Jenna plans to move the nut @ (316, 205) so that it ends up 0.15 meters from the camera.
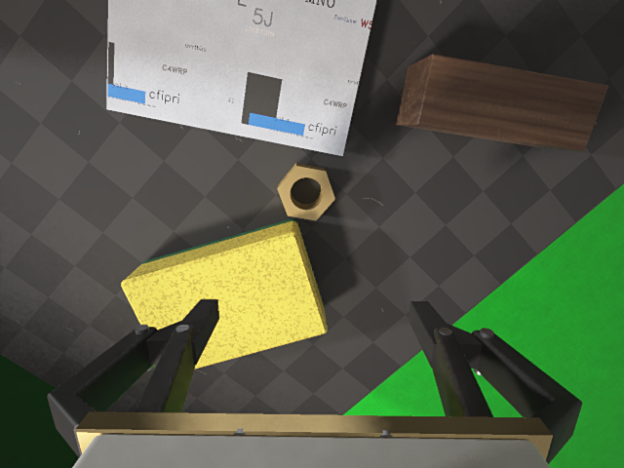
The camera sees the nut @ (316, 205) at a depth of 0.22 meters.
